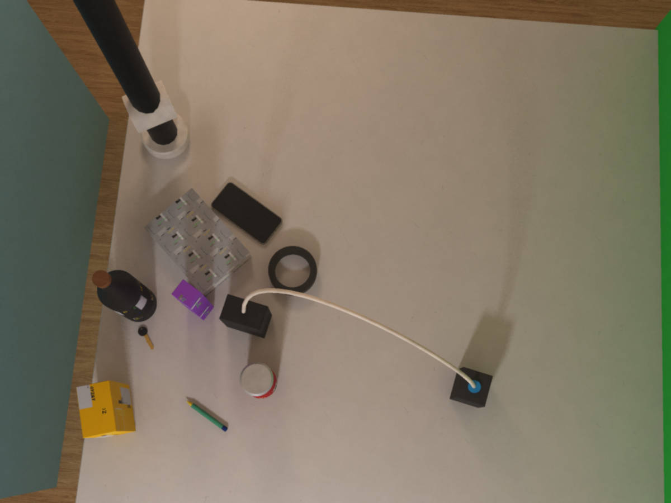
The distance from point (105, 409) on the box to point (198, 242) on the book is 0.4 m.
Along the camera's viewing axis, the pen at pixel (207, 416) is 1.66 m out.
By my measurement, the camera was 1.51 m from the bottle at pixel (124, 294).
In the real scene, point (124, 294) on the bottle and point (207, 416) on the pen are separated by 0.33 m, point to point.
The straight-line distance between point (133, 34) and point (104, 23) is 1.57 m.
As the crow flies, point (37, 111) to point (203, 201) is 0.66 m.
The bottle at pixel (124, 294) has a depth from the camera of 1.51 m.
